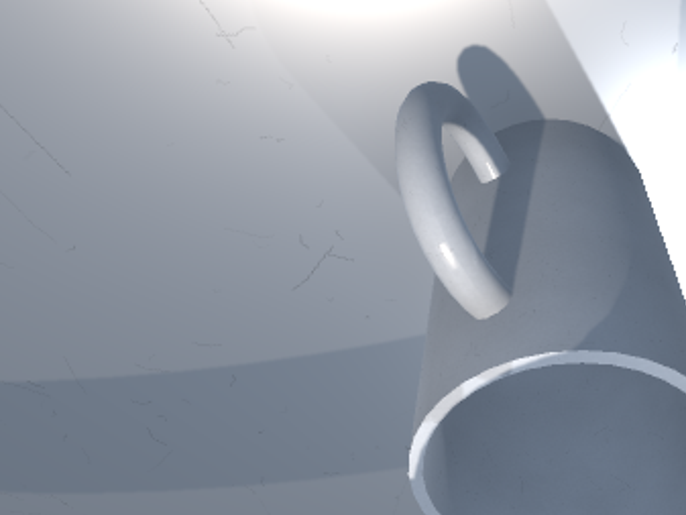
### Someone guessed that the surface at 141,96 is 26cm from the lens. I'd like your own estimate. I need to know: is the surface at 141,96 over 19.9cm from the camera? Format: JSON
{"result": true}

